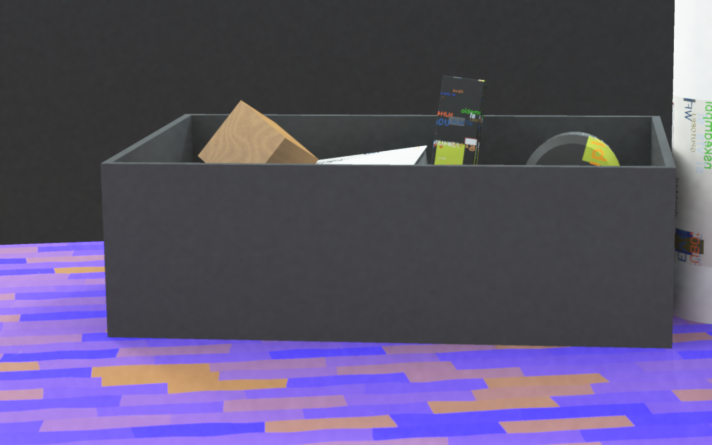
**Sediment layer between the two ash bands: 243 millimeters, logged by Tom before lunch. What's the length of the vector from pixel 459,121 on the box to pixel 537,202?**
158 millimeters

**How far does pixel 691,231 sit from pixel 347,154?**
316 millimeters

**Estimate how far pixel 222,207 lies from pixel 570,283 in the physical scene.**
236 millimeters

